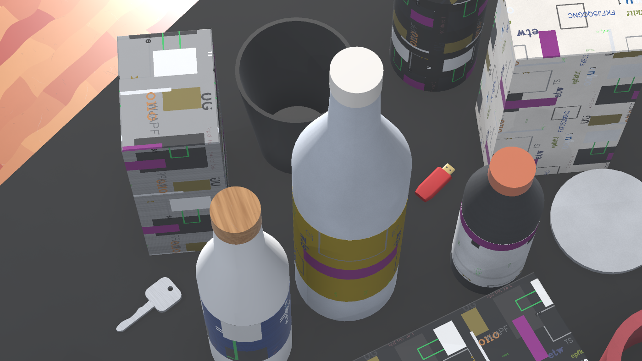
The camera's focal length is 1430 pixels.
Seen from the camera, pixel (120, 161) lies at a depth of 1.105 m.
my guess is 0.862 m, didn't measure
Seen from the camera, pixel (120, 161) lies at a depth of 1.105 m.
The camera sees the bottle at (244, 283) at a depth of 0.885 m.
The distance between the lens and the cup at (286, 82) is 1.094 m.
